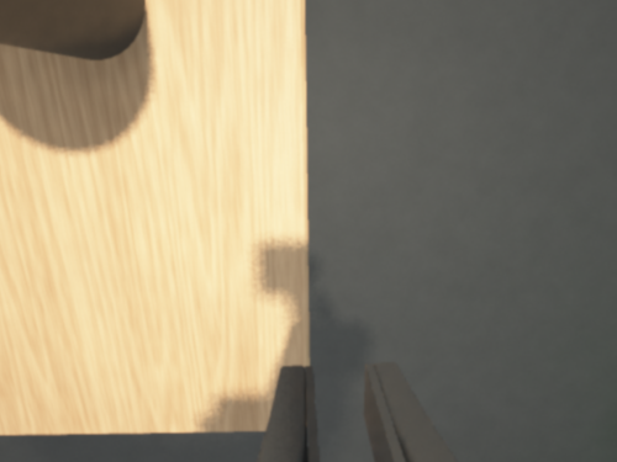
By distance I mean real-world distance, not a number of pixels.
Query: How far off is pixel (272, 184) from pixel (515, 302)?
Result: 36.3 inches
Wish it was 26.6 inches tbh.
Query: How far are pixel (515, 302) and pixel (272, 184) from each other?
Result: 36.3 inches
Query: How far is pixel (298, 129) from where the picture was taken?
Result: 7.3 inches
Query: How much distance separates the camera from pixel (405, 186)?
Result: 32.9 inches
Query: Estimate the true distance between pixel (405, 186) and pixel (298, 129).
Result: 27.2 inches
